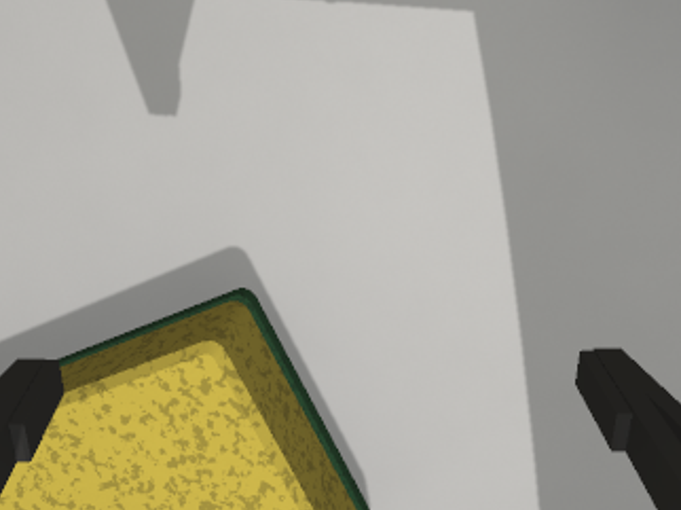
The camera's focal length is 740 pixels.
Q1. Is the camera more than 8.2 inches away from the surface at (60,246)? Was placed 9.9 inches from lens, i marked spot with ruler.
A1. Yes.

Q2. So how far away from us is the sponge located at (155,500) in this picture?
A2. About 9.3 inches.

